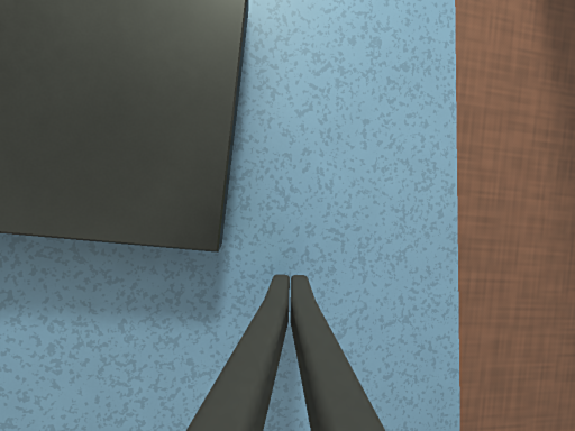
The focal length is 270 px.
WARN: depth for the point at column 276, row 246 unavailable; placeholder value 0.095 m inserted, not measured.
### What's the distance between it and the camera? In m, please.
around 0.138 m

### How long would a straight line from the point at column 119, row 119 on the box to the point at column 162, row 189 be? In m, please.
around 0.03 m

